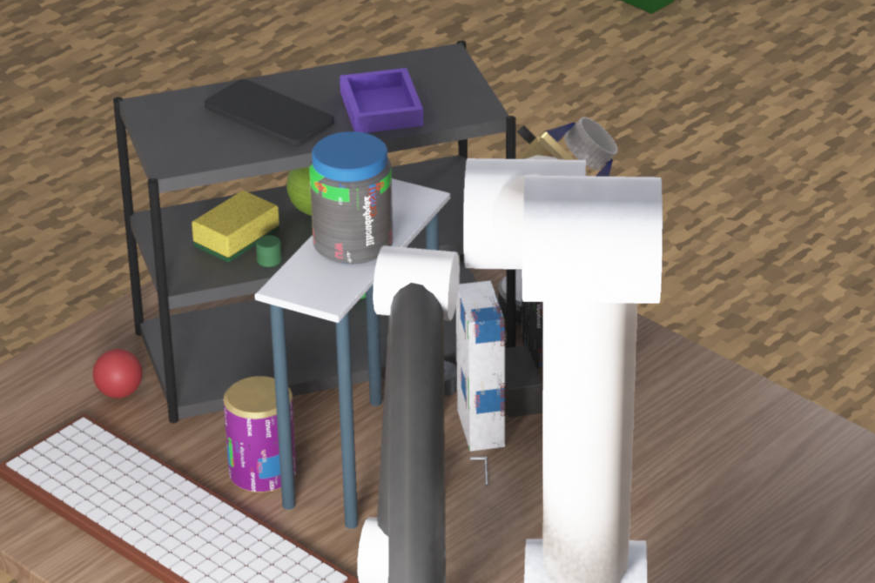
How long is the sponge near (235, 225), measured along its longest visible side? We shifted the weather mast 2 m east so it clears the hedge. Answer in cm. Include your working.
Depth ≈ 307.2 cm
Opposite edges: (200, 248), (272, 203)
Size in the image = sqrt((272 - 200)^2 + (248 - 203)^2) = 85 px
Focal length ≈ 2720 px
Real size = depth * size in the image / focal length = 307.2 * 85 / 2720 = 9.6 cm
